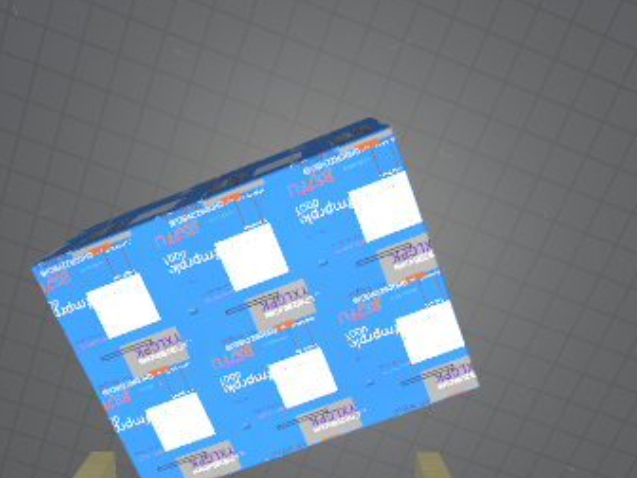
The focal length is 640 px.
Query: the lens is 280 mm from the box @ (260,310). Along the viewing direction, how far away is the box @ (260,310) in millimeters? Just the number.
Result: 280
